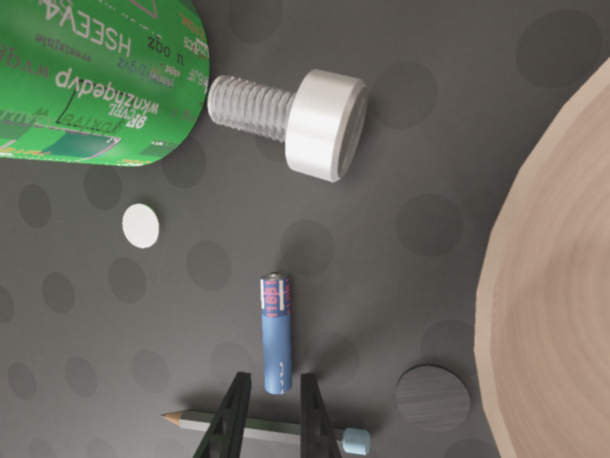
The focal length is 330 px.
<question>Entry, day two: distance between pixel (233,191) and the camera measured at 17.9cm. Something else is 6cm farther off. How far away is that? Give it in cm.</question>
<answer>That would be 23.9cm.</answer>
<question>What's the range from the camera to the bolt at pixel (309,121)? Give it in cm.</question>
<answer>12.1cm.</answer>
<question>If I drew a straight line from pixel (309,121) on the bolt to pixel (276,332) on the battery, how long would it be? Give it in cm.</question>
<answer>It comes to 10.3cm.</answer>
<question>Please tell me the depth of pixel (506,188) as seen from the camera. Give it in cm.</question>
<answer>The camera is 14.3cm from pixel (506,188).</answer>
